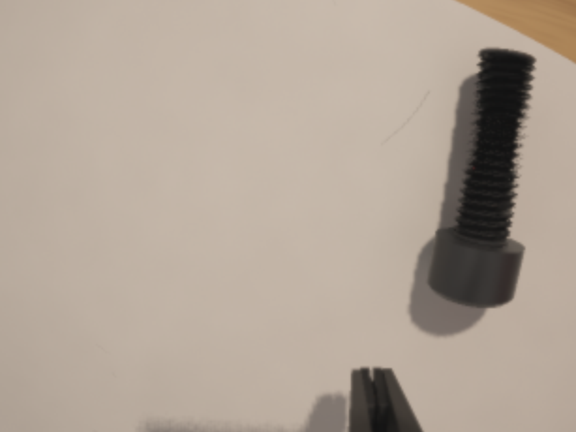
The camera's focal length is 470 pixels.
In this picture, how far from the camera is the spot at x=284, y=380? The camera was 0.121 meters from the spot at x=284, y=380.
Based on your figure, 0.121 meters.
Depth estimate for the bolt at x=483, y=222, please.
The depth is 0.093 meters.
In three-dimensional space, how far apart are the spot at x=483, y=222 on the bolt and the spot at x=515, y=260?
It comes to 0.01 meters.
